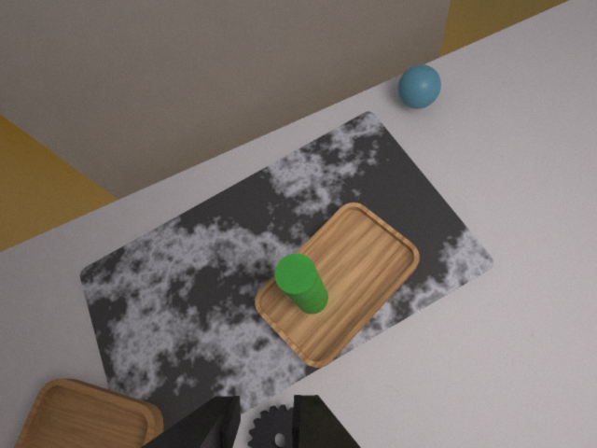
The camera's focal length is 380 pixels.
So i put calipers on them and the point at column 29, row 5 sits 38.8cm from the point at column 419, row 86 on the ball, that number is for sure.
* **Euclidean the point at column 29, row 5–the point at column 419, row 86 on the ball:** 38.8cm
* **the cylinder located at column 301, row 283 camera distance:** 19cm
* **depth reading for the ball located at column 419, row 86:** 26.9cm
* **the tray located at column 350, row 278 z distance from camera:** 24.9cm
